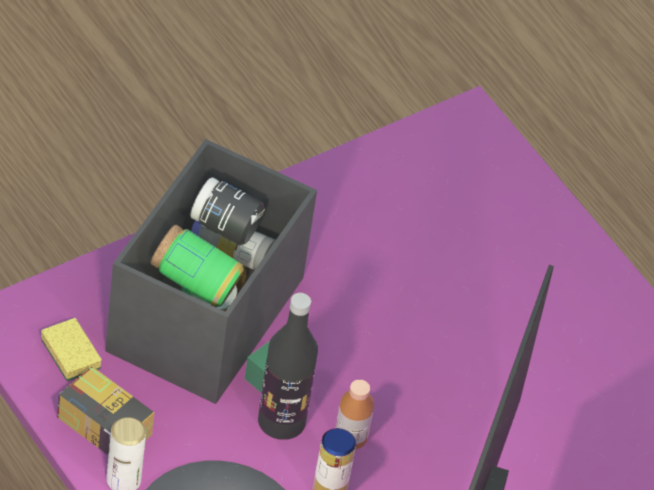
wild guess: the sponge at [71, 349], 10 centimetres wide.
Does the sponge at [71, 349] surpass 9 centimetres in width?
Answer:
no
